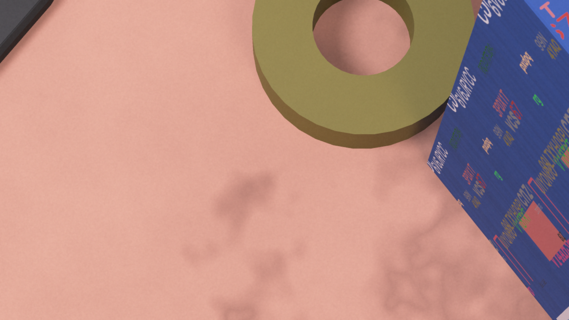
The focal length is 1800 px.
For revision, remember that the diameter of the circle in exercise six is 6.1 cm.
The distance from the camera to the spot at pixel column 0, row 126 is 58 cm.
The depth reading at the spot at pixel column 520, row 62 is 42 cm.
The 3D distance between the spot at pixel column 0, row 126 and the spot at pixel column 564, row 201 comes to 20 cm.
